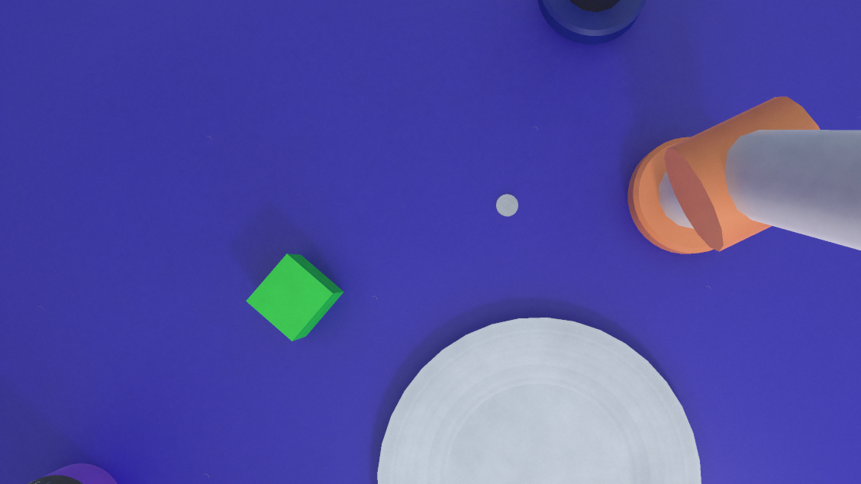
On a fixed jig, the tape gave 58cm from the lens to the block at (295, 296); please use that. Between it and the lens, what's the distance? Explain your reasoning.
Distance from the camera ~ 58.0 cm (as stated)
No estimate is needed, so the answer is 58.0 cm.
